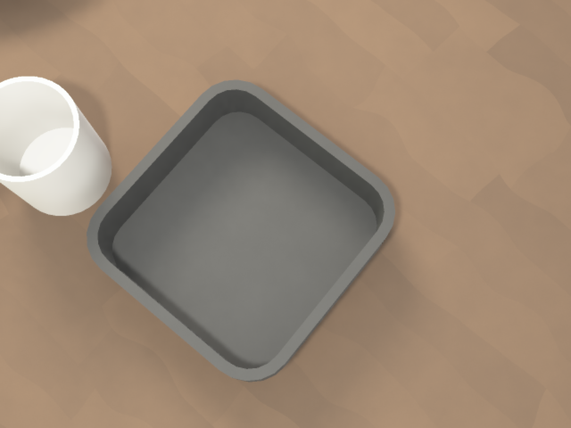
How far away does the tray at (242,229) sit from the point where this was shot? 50.3 cm
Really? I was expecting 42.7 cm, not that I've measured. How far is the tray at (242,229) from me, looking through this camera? 50.3 cm
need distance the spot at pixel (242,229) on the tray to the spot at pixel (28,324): 16 cm
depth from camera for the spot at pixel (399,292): 49.6 cm
